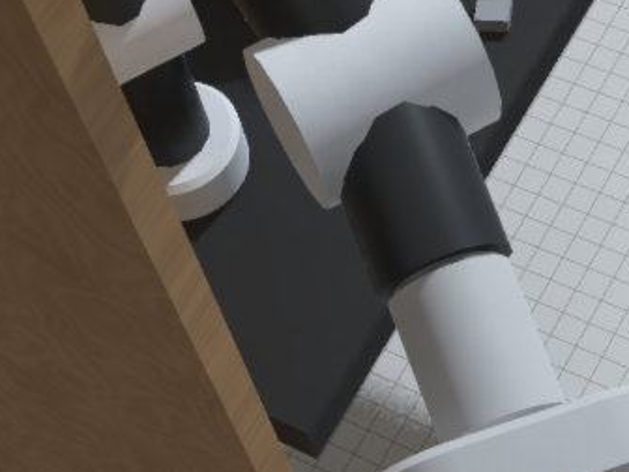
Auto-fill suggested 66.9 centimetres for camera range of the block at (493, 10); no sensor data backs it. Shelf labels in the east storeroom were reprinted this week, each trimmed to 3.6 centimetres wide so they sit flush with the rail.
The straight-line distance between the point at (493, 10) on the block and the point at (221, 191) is 19.4 centimetres.
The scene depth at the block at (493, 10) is 100.5 centimetres.
